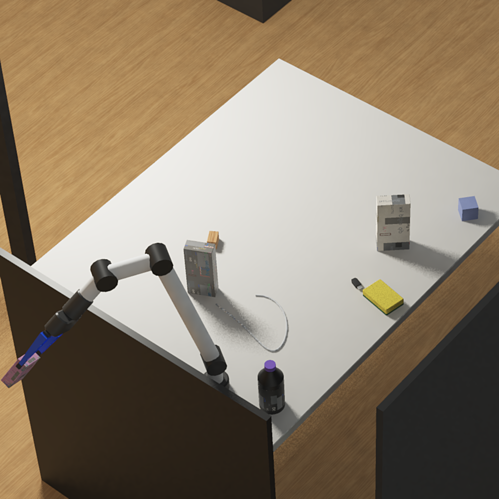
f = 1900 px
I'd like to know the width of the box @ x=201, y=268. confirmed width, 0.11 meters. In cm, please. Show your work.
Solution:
Physical span ≈ 11.0 cm (from the question)
Answer: 11.0 cm
